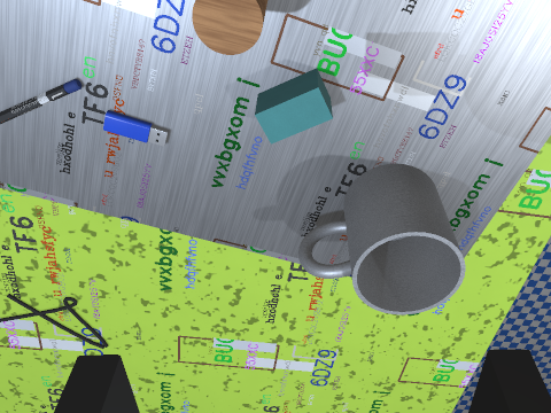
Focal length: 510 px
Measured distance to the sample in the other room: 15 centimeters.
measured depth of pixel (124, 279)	46 centimeters
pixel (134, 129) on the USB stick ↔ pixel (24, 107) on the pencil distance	7 centimeters
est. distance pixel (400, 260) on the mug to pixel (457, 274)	6 centimeters
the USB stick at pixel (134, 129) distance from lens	36 centimeters
